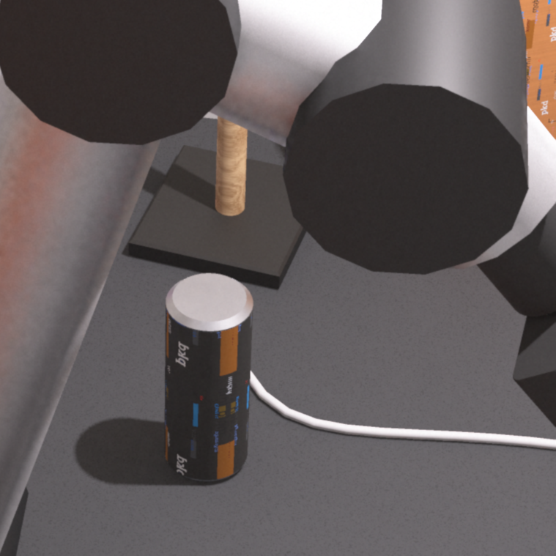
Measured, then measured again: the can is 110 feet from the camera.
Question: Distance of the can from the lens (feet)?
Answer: 110 feet can't be right. It looks like about 5.1 feet.

